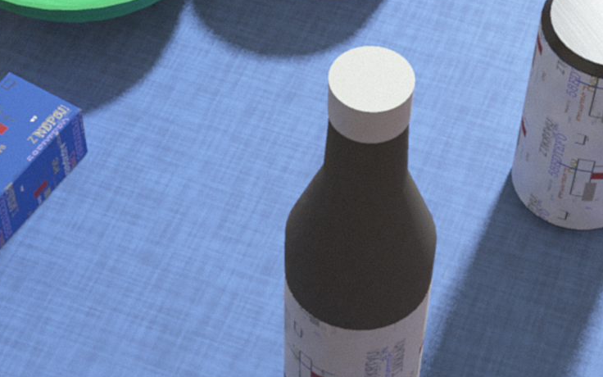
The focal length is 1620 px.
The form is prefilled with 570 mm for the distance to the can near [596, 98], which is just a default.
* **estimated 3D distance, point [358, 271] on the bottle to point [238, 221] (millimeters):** 206
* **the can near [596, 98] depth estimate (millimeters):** 727
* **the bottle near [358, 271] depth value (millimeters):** 613
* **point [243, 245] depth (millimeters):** 803
